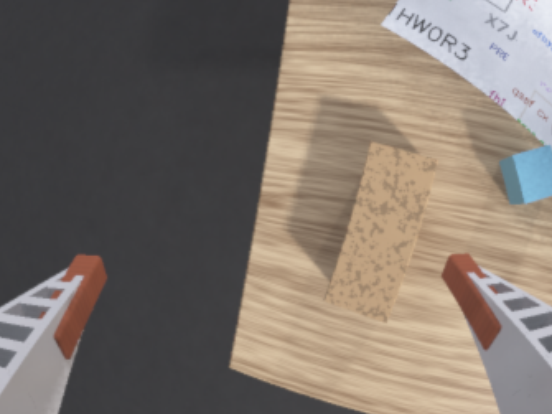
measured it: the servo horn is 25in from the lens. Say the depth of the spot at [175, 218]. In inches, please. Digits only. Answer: 41.3
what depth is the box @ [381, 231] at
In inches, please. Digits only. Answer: 6.9
